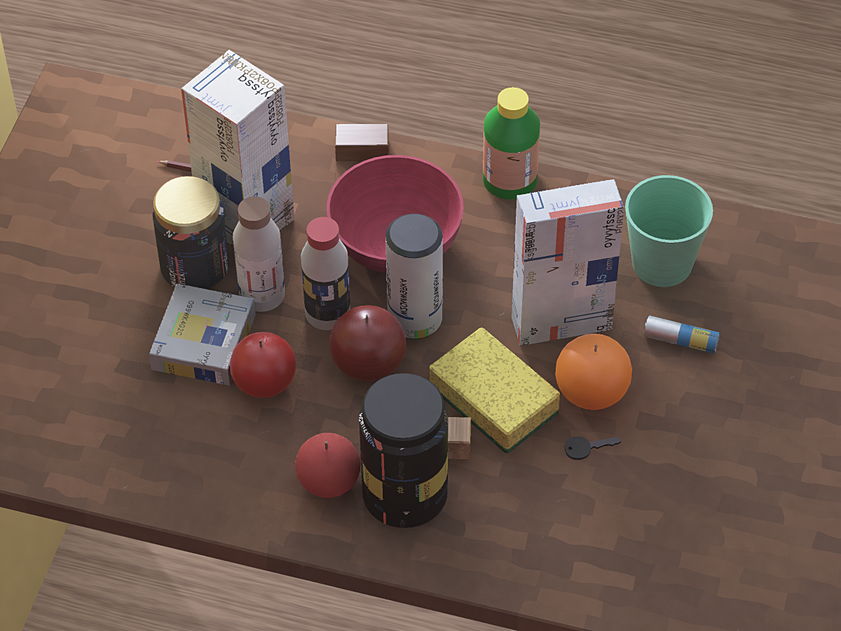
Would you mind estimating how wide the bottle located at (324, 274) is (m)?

0.04m

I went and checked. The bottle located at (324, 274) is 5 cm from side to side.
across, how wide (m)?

0.05m

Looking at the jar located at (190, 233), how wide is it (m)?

0.08m

